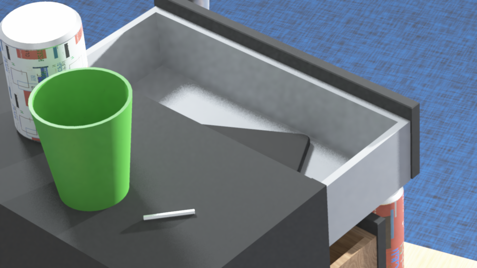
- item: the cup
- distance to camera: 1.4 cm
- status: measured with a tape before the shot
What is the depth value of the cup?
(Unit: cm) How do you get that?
1.4 cm can't be right, so I'll go by the picture.
Actual size ≈ 12.3 cm
Edge pixels: (80, 67), (80, 210)
Apparent size = 210 − 67 = 143 px
Focal length ≈ 1690 px
Distance = focal length × actual size ÷ apparent size = 1690 × 12.3 ÷ 143 = 145.4 cm
